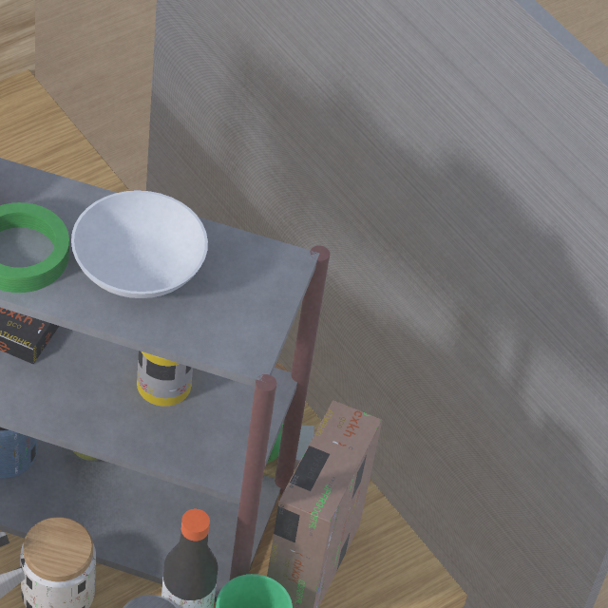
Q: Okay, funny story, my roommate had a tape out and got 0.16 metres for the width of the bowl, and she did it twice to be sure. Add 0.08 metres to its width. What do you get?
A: 0.24 metres
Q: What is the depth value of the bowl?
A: 2.43 metres
